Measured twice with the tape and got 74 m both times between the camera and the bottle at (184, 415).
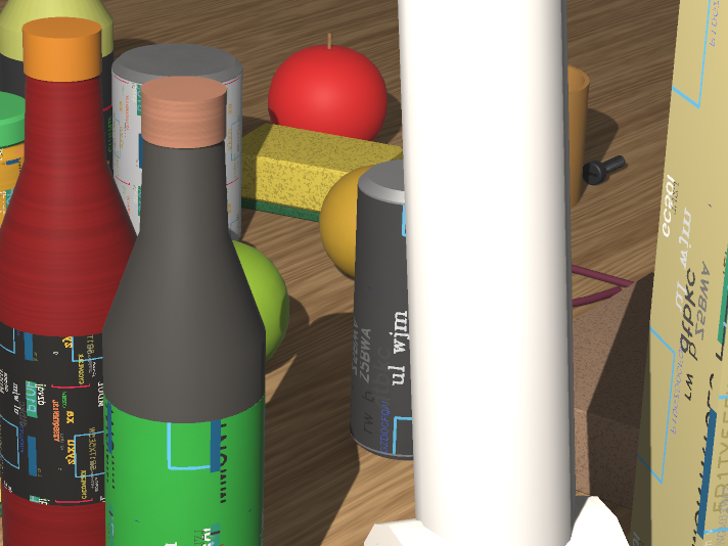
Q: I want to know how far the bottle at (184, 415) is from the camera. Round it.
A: It looks closer to 74 cm, so I'd double-check that 74 m.
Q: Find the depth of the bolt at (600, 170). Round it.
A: 133 cm.
